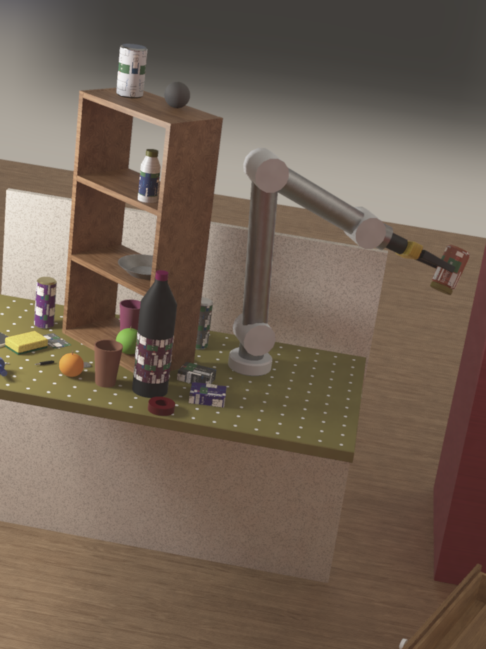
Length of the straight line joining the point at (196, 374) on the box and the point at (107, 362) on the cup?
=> It's about 0.24 meters.
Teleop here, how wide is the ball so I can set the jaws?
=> 0.06 meters, roughly.
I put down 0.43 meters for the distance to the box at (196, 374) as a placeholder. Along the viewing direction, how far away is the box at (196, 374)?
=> The depth is 3 meters.
